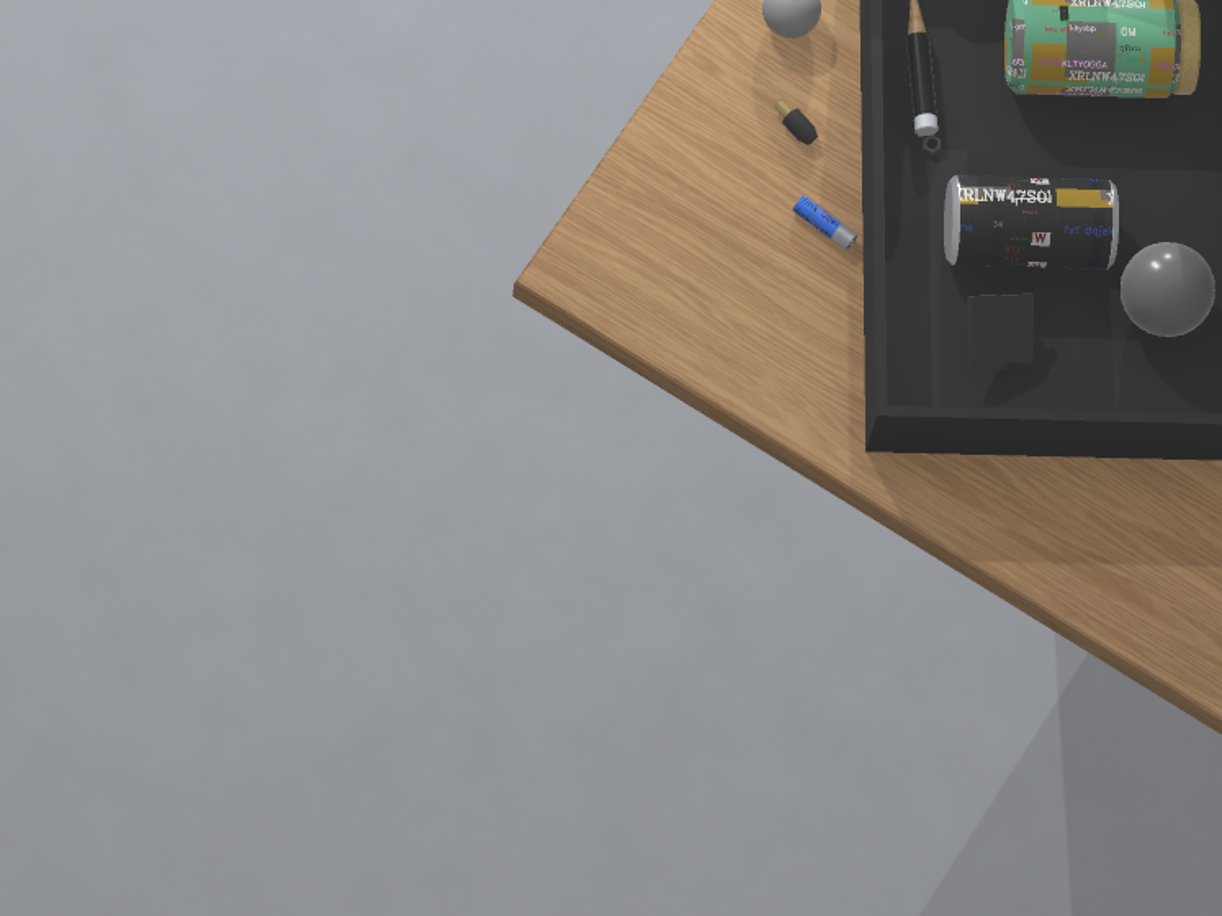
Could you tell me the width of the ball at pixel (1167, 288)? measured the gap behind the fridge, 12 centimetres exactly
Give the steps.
Depth ≈ 452.9 cm
Edge pixels: (1121, 289), (1214, 289)
Apparent size = 1214 − 1121 = 93 px
Focal length ≈ 6220 px
True size = depth × apparent size / focal length = 452.9 × 93 / 6220 = 6.8 cm
